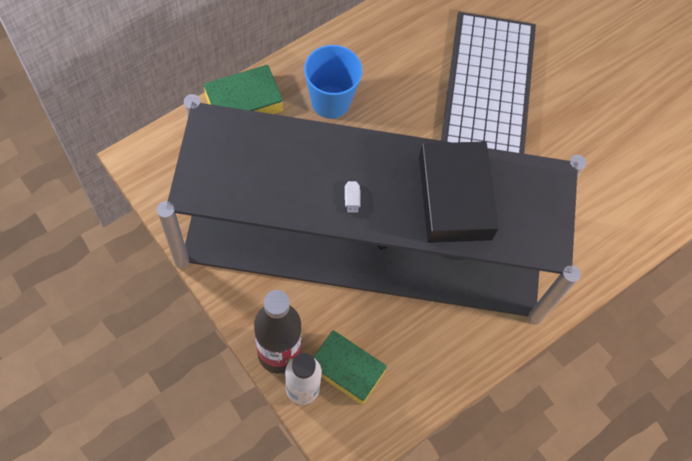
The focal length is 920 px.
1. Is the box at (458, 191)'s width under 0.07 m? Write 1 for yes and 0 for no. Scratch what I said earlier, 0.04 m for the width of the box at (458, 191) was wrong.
0
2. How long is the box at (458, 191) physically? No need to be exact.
0.13 m
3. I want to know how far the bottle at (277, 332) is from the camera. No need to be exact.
1.13 m
